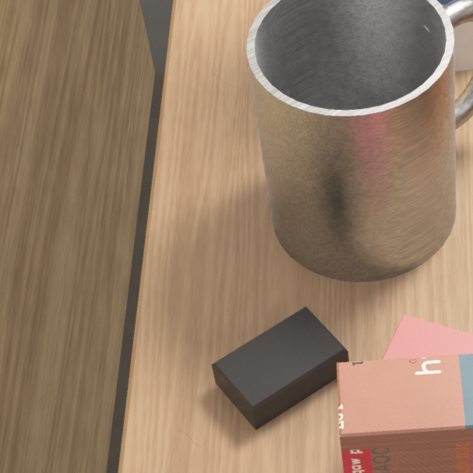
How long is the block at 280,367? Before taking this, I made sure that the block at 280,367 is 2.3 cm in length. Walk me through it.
Physical size = 2.3 cm (your figure)
There's nothing to calculate: the length is 2.3 cm.
